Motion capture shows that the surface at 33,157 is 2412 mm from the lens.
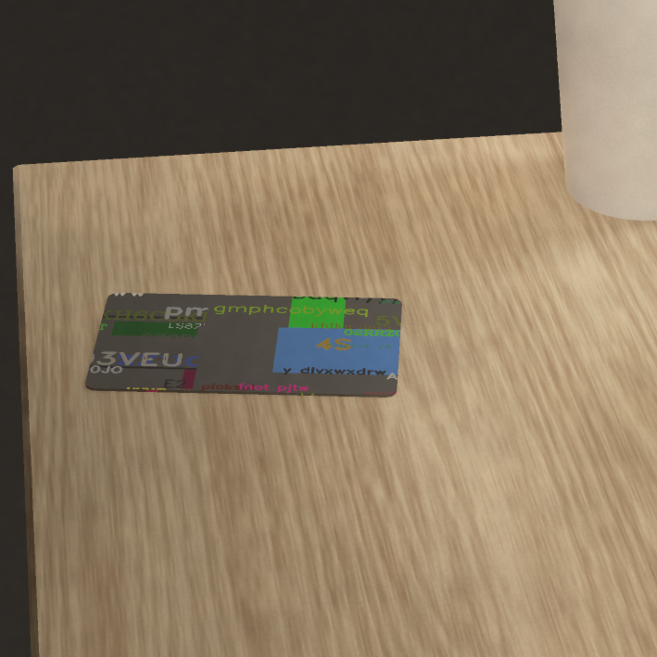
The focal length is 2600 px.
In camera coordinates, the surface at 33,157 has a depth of 2412 mm.
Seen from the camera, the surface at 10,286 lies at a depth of 2196 mm.
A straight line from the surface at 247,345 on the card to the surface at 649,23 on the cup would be 145 mm long.
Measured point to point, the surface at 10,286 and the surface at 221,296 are 1490 mm apart.
